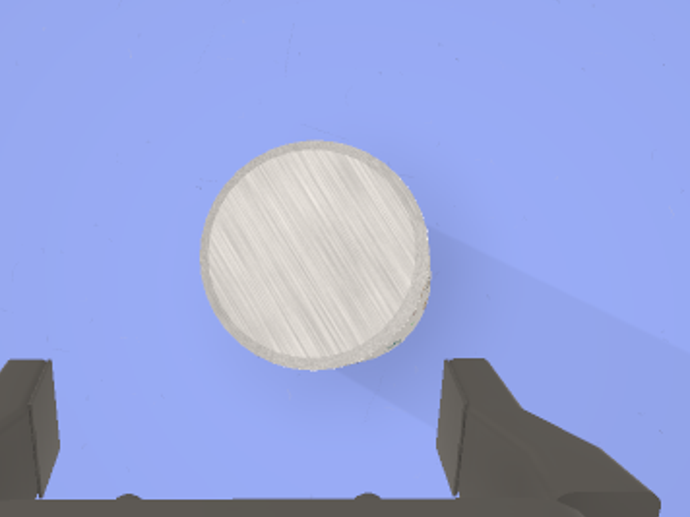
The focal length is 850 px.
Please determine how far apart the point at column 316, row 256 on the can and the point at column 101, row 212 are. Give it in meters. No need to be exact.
0.16 m
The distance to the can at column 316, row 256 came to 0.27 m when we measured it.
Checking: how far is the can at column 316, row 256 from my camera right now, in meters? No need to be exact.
0.27 m
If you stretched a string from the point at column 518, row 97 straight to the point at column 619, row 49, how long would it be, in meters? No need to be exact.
0.05 m
